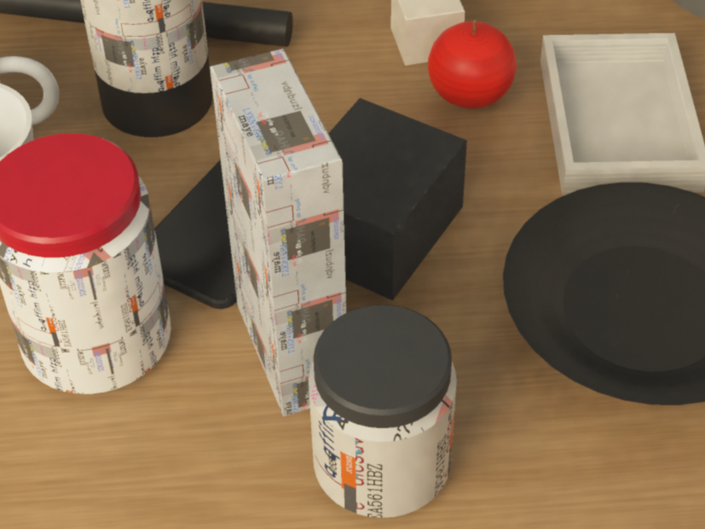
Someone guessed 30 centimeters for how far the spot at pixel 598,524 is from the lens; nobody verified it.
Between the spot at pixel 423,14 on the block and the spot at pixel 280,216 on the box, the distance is 33.4 centimeters.
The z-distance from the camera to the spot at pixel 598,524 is 74.7 centimeters.
